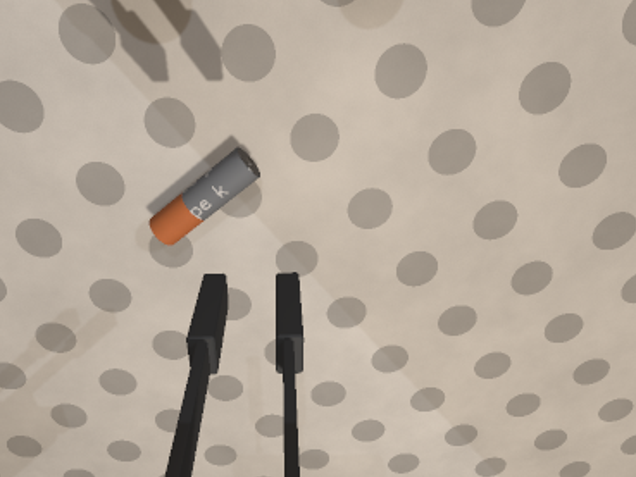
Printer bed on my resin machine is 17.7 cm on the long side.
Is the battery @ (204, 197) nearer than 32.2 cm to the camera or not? yes
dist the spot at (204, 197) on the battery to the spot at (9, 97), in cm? 11.7
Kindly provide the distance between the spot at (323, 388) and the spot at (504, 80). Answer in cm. 25.1
